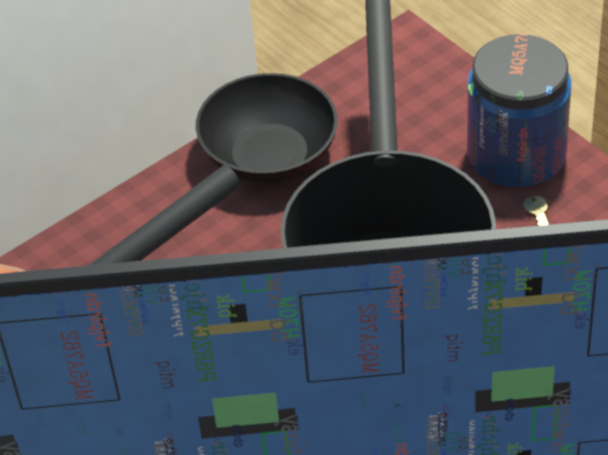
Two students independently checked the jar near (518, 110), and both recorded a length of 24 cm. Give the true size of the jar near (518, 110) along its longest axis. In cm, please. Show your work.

Physical size ≈ 24.0 cm (your figure)
No estimate is needed, so the answer is 24.0 cm.
